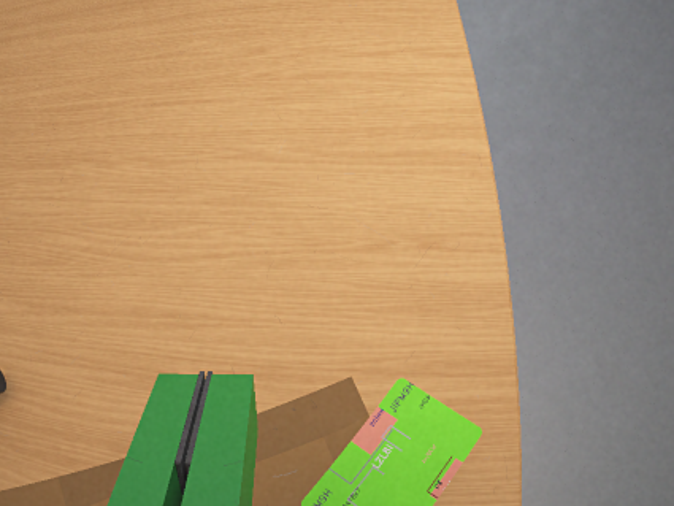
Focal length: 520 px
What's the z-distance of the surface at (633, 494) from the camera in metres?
0.968

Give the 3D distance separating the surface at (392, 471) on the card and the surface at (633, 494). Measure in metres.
1.072

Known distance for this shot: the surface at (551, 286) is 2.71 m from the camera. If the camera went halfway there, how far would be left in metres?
1.355

